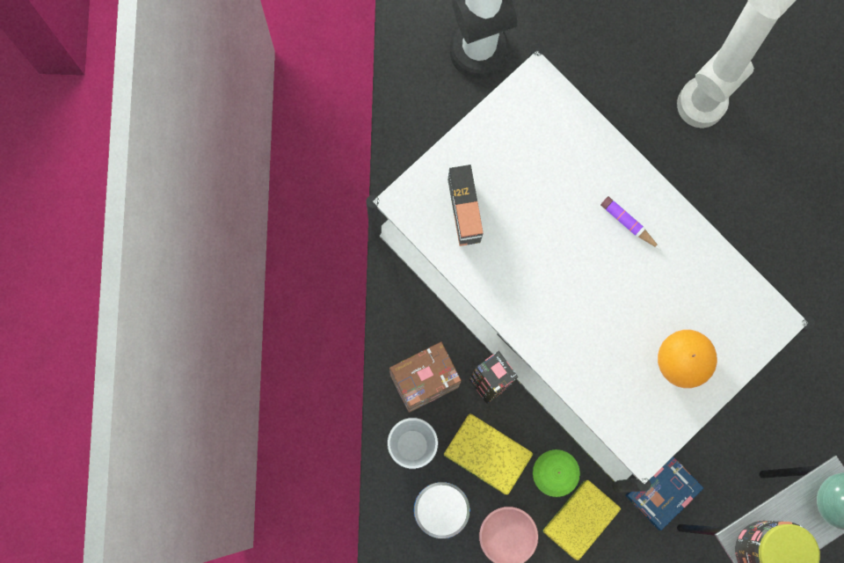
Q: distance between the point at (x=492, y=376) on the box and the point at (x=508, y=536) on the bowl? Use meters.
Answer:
0.28 m
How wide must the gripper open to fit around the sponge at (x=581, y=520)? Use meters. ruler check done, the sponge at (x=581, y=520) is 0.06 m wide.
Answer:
0.06 m
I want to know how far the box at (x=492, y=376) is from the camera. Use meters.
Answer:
1.67 m
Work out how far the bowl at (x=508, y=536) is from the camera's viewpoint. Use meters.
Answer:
1.82 m
